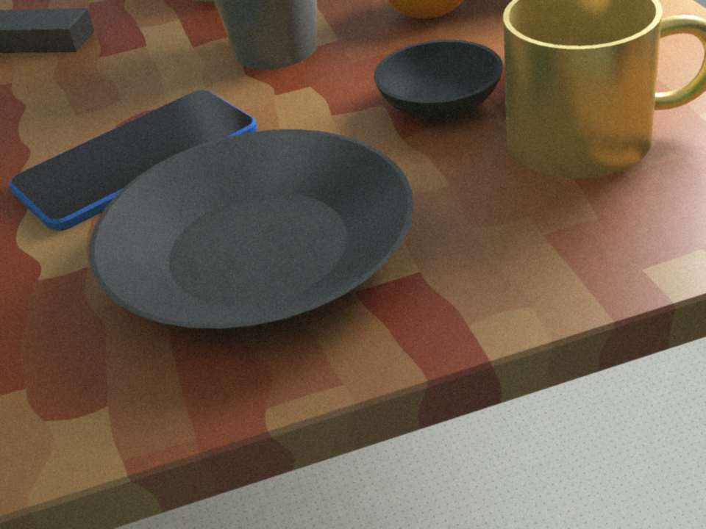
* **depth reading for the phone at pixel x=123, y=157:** 0.613 metres.
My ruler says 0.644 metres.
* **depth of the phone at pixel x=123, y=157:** 0.644 metres.
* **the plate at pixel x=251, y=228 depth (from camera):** 0.572 metres.
